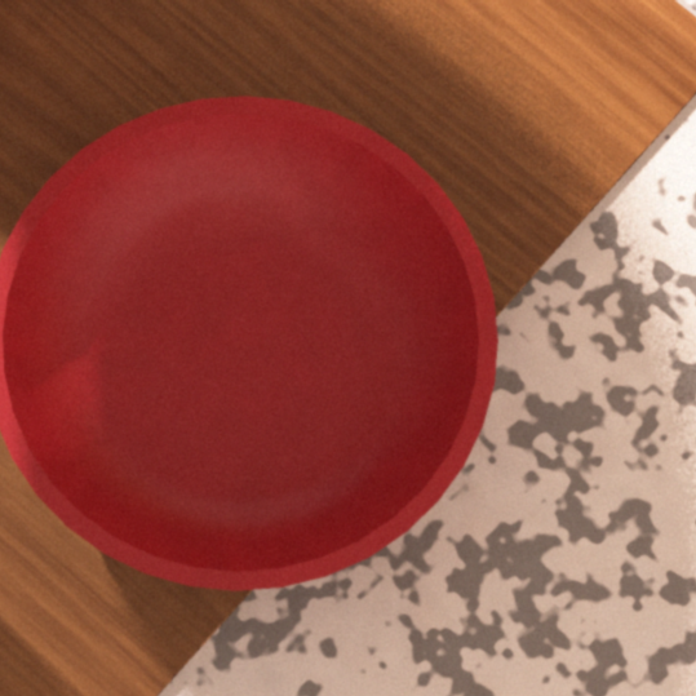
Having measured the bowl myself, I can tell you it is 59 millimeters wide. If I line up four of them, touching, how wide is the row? That would be 236 millimeters.
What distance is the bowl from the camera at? The camera is separated from the bowl by 278 millimeters.
